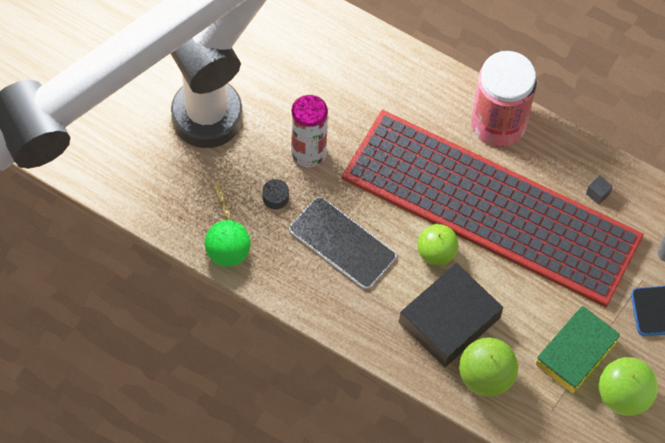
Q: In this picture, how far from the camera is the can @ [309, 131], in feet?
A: 8.4 feet
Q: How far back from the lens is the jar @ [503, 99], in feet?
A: 8.4 feet
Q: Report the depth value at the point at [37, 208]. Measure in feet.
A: 12 feet
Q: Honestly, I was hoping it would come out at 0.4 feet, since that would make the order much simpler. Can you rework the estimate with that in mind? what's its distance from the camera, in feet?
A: 12 feet
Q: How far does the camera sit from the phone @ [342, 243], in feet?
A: 8.5 feet
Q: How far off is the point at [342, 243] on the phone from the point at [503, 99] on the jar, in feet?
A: 1 foot
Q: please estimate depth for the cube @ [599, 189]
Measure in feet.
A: 8.6 feet
